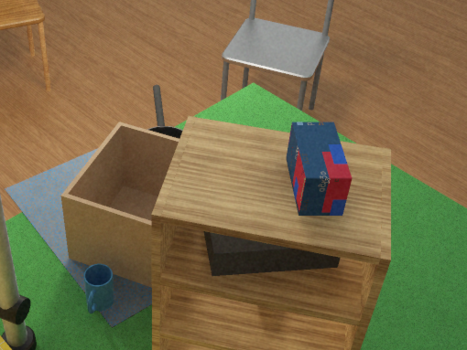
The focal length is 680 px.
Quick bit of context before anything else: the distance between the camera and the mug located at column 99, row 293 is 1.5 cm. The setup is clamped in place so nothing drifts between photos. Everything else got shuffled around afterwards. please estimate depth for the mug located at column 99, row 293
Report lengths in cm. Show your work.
1.5 cm can't be right, so I'll go by the picture.
Actual size: about 6.4 cm
Opposite edges: (85, 289), (113, 286)
Apparent size = sqrt((113 - 85)^2 + (289 - 286)^2) = 28 px
Distance = focal length * actual size / apparent size = 680 * 6.4 / 28 = 155.4 cm
